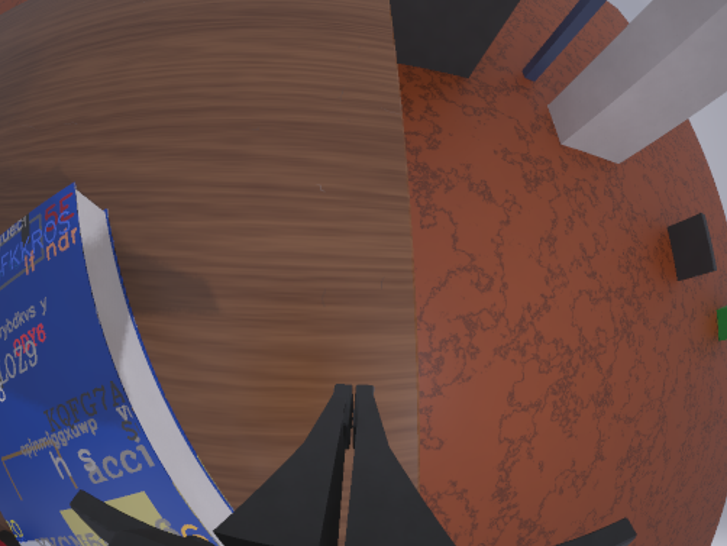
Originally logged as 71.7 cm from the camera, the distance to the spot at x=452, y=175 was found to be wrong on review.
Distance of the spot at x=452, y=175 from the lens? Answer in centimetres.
Somewhere near 106.5 cm.

